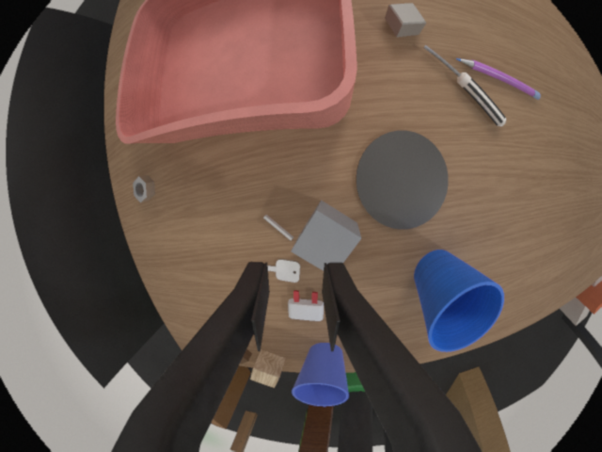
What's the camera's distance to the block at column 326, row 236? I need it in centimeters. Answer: about 17.1 cm
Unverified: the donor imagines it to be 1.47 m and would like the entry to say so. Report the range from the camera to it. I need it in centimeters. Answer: about 17.1 cm
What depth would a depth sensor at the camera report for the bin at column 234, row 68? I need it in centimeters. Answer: about 17.3 cm
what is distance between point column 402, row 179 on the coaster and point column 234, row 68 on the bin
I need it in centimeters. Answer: about 21 cm
